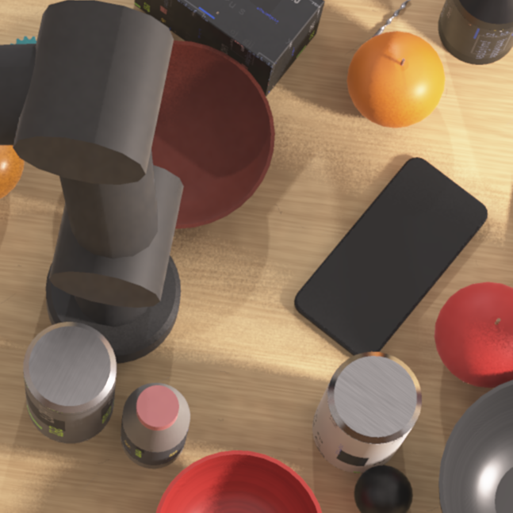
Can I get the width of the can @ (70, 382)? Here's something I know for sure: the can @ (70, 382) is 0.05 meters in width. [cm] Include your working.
Physical size = 5.0 cm (given)
So the width is 5.0 cm.
